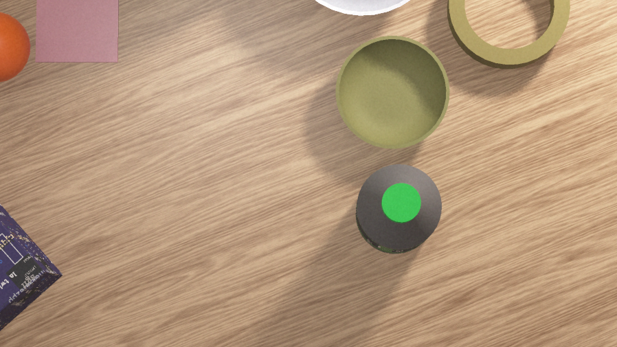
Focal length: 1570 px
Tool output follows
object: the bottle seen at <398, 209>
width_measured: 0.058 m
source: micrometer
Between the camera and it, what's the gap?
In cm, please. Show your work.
Real span = 5.8 cm (your figure)
Edge pixels: (366, 240), (429, 176)
Span in pixels = √((429 − 366)² + (240 − 176)²) = 90 px
Distance from the camera = focal length × real span ÷ span in pixels = 1570 × 5.8 ÷ 90 = 101.2 cm
